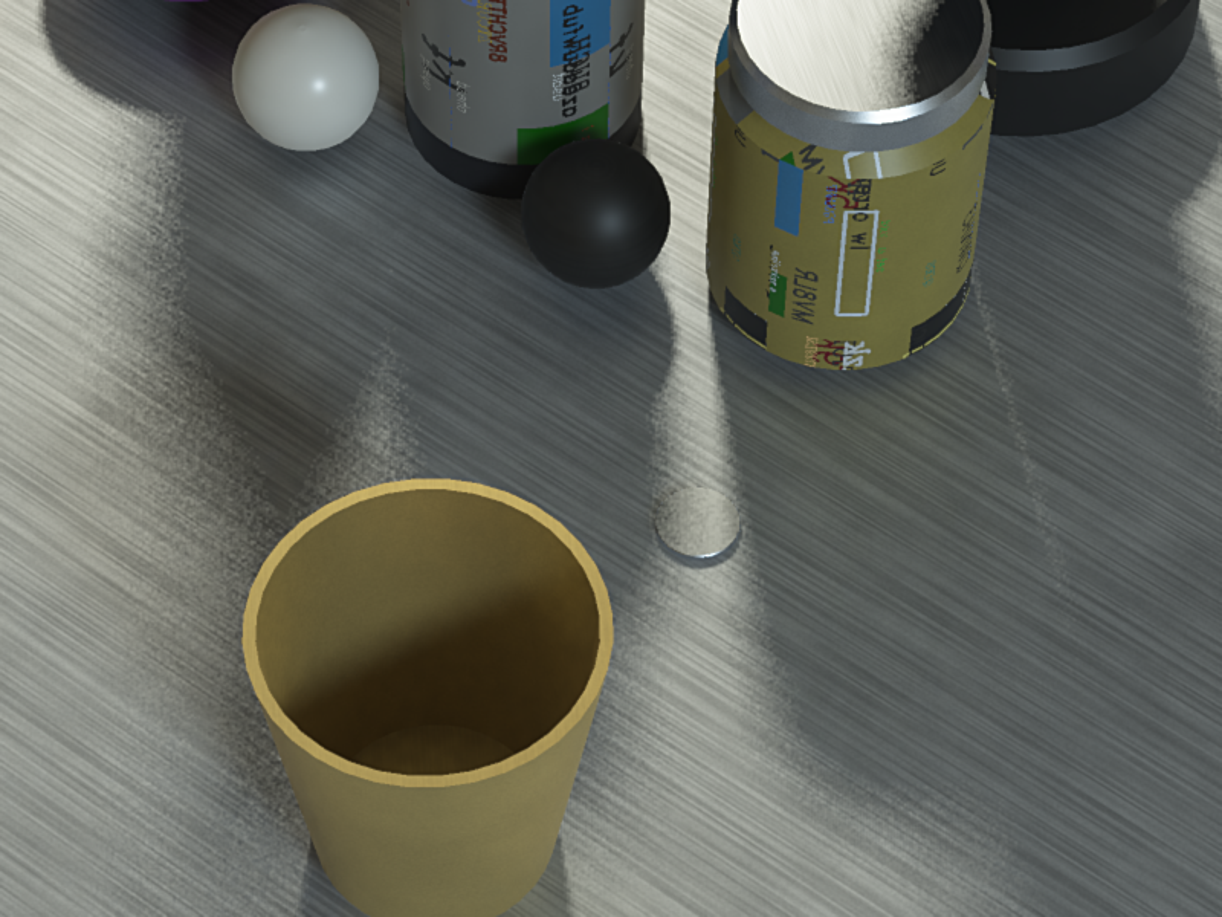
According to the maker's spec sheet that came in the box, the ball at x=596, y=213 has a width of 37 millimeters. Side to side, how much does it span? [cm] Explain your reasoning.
Real size = 3.7 cm (your figure)
So the width is 3.7 cm.
